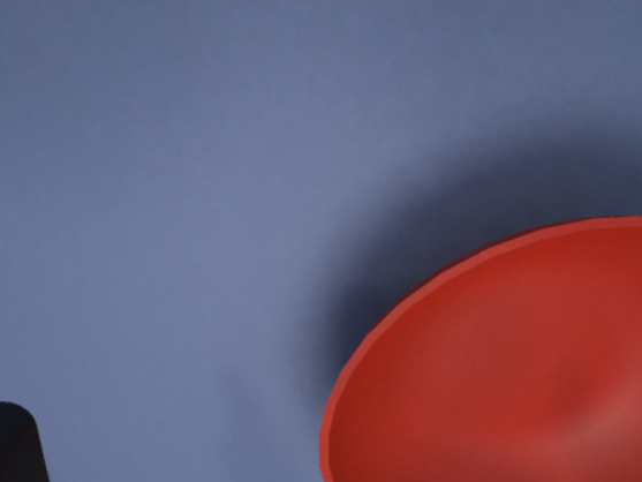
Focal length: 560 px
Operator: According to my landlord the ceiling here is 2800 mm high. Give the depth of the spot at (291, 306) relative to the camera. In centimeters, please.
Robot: 19.1
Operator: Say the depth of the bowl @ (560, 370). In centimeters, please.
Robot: 21.2
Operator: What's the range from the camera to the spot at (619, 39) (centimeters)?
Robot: 15.6
